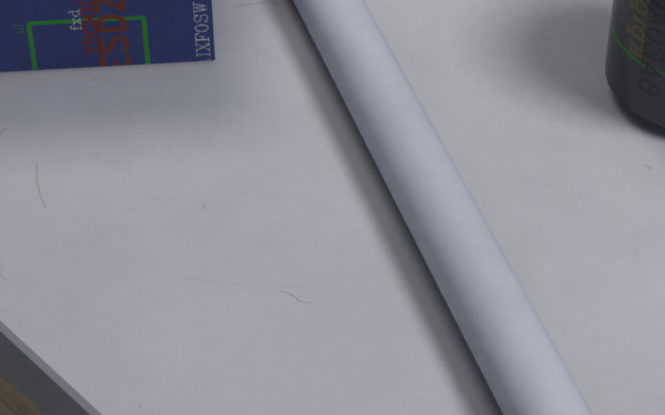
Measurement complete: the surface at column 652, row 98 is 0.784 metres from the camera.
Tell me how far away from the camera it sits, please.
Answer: 0.784 metres
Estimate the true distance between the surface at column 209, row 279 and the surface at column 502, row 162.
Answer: 0.139 metres
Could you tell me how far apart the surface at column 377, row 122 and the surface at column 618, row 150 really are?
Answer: 0.106 metres
